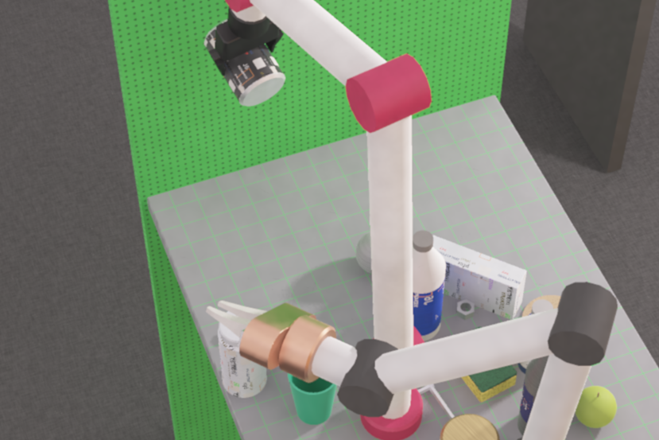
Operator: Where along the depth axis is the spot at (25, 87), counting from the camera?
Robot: It's about 4.07 meters away.
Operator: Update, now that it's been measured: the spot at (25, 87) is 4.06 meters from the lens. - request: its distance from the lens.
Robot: According to the information above, 4.06 meters.
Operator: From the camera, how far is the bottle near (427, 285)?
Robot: That's 2.36 meters.
